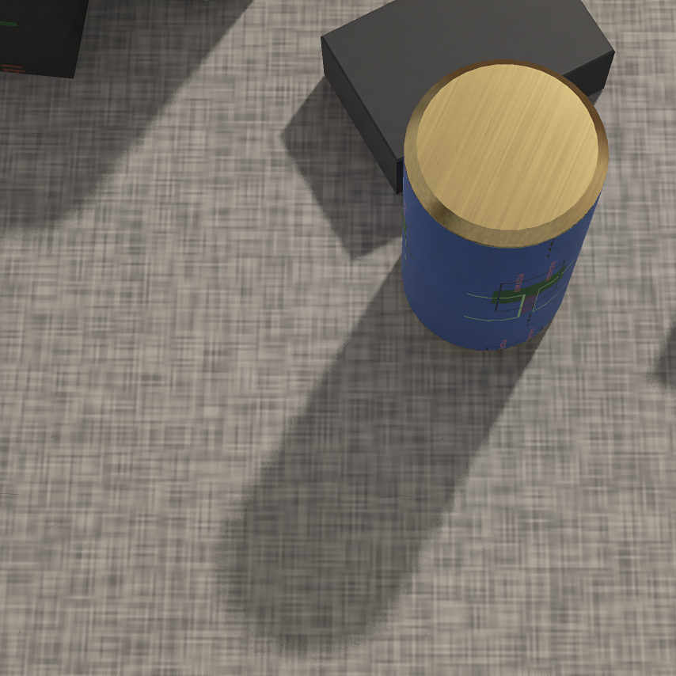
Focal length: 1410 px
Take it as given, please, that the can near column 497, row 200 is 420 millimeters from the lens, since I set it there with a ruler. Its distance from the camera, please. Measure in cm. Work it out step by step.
Depth = 42.0 cm, as given
So the depth is 42.0 cm.
